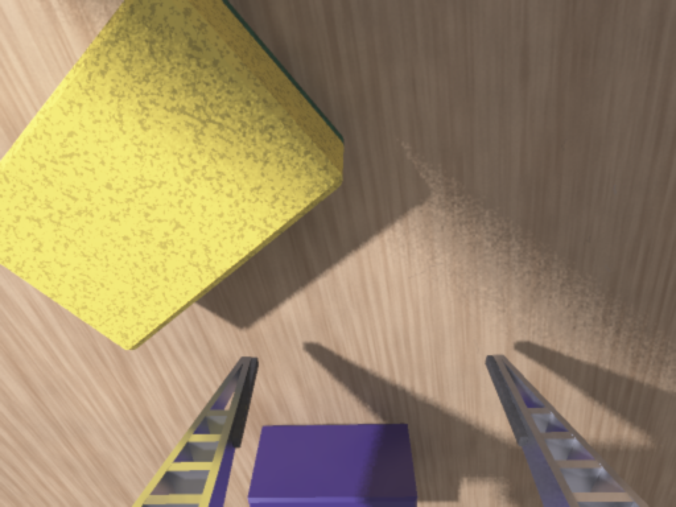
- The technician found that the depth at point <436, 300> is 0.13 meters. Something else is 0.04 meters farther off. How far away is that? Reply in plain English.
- It works out to 0.17 meters.
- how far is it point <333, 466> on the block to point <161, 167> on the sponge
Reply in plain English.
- Straight line: 0.11 meters.
